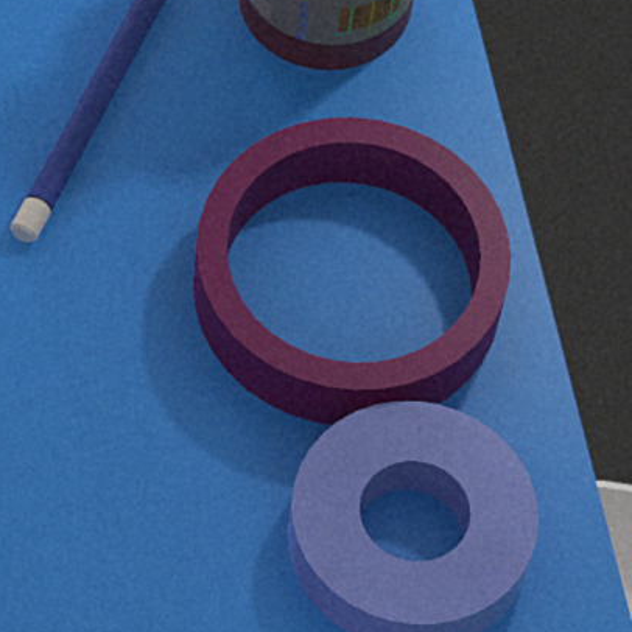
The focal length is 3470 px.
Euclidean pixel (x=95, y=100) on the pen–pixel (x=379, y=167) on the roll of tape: 91 millimetres
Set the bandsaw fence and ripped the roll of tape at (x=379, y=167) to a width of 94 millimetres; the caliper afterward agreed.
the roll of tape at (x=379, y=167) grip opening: 94 millimetres
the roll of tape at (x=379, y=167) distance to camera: 1071 millimetres
